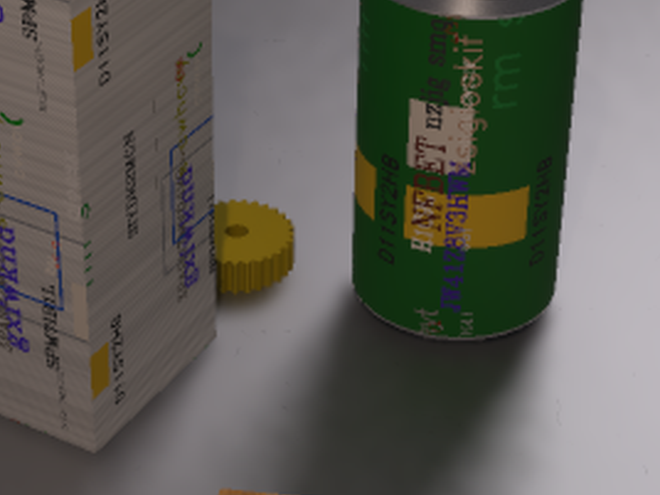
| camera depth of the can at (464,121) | 62 centimetres |
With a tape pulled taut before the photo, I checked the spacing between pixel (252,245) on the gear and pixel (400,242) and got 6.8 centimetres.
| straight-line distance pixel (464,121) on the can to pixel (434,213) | 3.7 centimetres |
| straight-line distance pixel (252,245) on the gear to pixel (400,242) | 6.8 centimetres |
